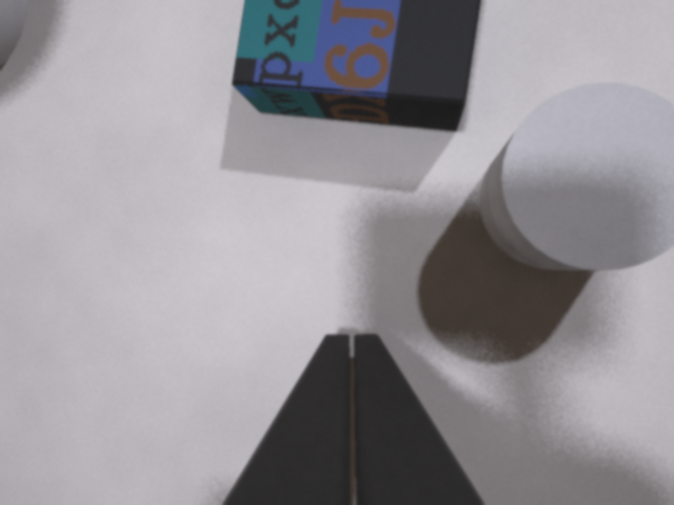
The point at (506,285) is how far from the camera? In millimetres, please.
Its depth is about 110 mm.

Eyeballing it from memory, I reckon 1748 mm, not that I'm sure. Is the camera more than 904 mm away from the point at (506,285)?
No

